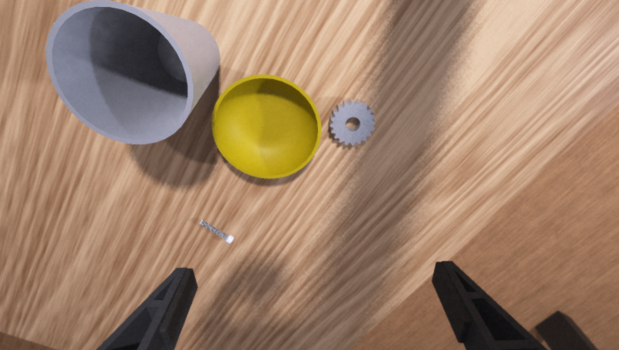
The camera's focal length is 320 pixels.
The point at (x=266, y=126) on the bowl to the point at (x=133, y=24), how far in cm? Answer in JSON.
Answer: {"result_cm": 12.9}
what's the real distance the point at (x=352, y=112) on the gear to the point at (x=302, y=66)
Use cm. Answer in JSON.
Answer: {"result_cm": 6.1}
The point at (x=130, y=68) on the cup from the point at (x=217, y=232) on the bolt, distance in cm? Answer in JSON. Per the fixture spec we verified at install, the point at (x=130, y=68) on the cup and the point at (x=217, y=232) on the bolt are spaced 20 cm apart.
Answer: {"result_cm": 20}
